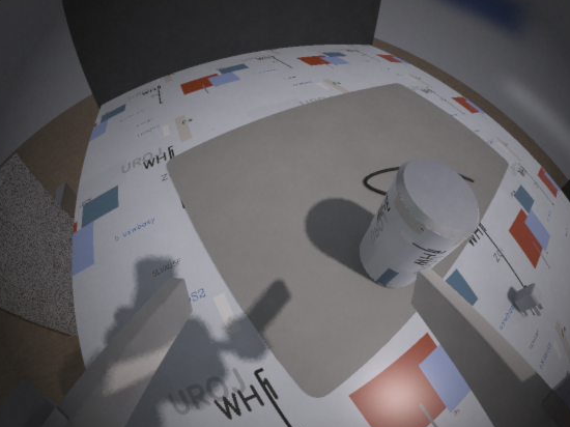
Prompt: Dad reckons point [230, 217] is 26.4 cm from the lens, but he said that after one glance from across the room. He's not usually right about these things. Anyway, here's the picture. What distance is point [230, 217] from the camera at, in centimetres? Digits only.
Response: 25.7

